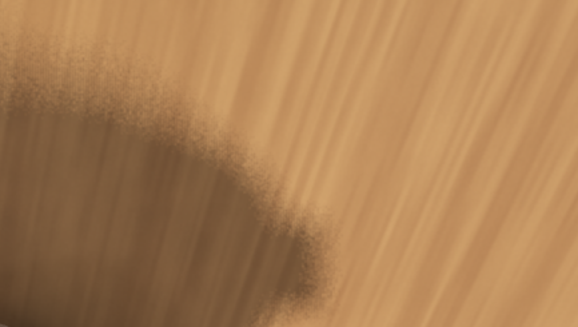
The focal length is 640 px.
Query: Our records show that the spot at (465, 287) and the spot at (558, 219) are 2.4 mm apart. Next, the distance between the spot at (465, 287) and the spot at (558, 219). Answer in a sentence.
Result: I think there's been a mix-up: it looks like 2.4 cm, not 2.4 mm.
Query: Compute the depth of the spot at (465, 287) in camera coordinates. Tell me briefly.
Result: About 14.3 cm.
